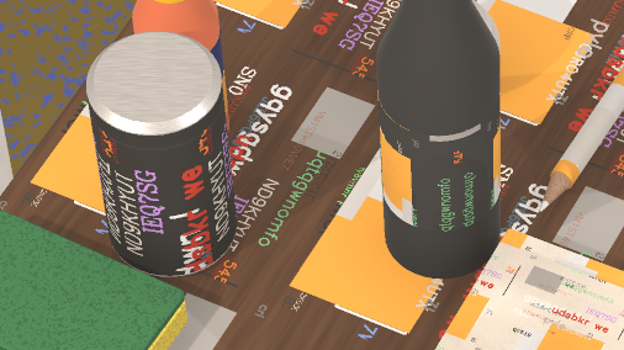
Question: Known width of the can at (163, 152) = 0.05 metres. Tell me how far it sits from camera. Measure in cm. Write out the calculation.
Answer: True span ≈ 5.0 cm (your figure)
Edges: (97, 160), (228, 146)
Span in pixels = √((228 - 97)² + (160 - 146)²) = 132 px
Focal length ≈ 3390 px
Distance = focal length · true span / span in pixels = 3390 · 5.0 / 132 = 128.4 cm
